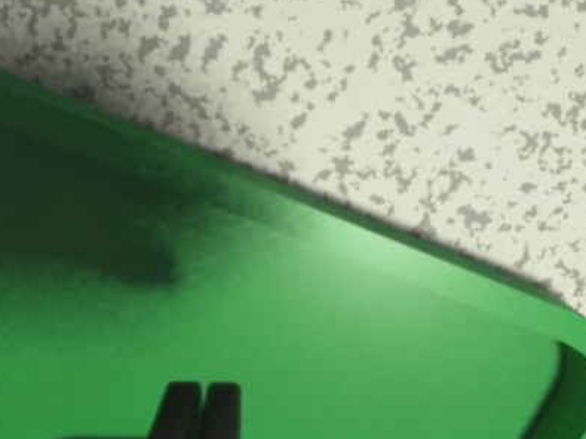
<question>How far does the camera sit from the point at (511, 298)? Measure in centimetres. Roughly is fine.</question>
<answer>13 cm.</answer>
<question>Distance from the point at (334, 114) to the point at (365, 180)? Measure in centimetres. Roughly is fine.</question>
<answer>2 cm.</answer>
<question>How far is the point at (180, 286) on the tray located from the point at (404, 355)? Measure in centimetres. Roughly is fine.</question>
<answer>6 cm.</answer>
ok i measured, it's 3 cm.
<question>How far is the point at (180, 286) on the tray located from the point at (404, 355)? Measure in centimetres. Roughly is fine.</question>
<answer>3 cm.</answer>
